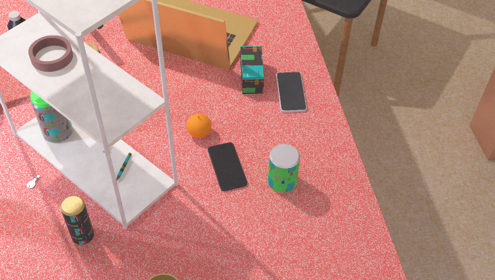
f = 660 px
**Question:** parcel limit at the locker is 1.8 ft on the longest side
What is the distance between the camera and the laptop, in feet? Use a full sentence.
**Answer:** The distance between the lens and the laptop is 5.9 ft.

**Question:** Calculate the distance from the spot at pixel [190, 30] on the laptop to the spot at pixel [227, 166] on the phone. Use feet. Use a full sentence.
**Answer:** Going straight from the spot at pixel [190, 30] on the laptop to the spot at pixel [227, 166] on the phone covers 1.3 ft.

